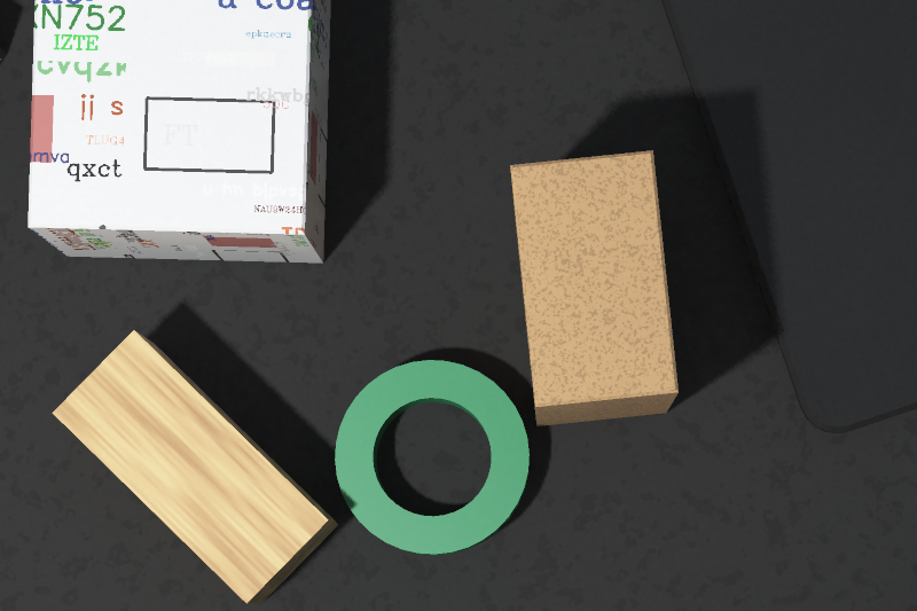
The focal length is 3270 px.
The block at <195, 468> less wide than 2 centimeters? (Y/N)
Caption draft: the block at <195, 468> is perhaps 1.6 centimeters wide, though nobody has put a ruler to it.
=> N
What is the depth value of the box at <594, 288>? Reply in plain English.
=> I'd estimate 81.6 centimeters.
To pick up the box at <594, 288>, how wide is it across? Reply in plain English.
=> My estimate is 3.6 centimeters.
